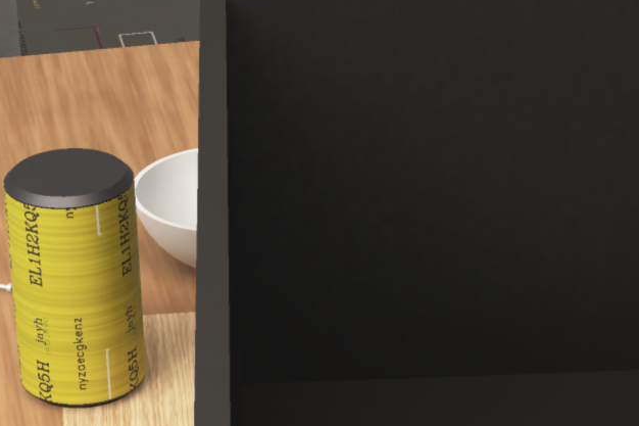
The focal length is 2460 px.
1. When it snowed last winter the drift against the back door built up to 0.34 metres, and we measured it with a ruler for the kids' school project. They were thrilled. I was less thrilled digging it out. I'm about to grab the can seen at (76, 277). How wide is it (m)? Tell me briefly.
Maybe 0.06 metres.
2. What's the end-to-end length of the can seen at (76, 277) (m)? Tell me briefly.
Somewhere around 0.13 metres.
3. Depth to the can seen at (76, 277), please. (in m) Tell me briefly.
1.24 metres, roughly.
